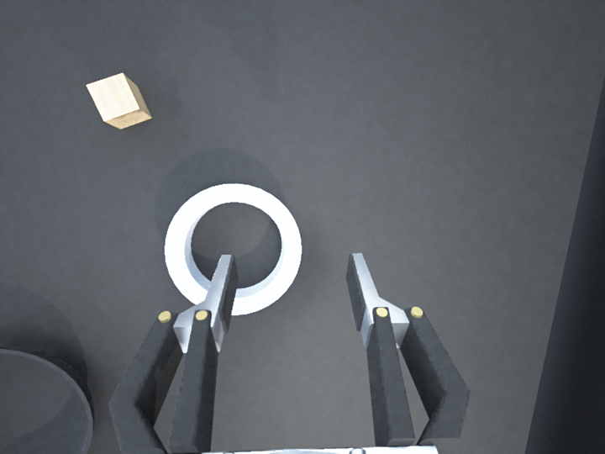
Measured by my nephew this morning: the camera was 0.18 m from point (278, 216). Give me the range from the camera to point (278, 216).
0.18 m.

